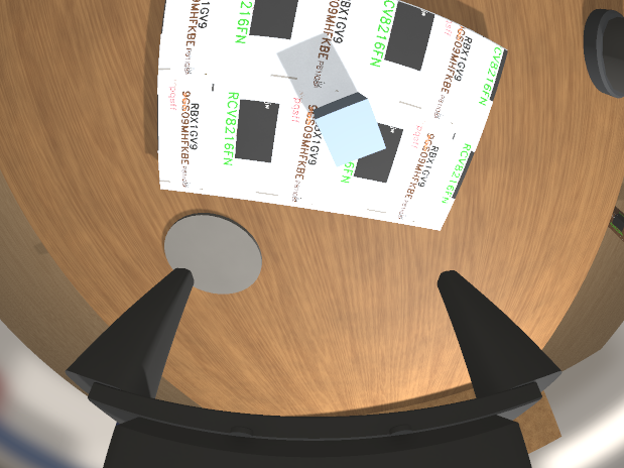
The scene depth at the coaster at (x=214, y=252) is 10 inches.
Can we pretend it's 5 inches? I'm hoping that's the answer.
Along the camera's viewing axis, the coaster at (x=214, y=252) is 10 inches out.
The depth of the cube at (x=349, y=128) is 6 inches.
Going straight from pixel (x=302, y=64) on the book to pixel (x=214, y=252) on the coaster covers 7 inches.
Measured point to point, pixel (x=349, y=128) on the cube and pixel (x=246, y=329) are 10 inches apart.
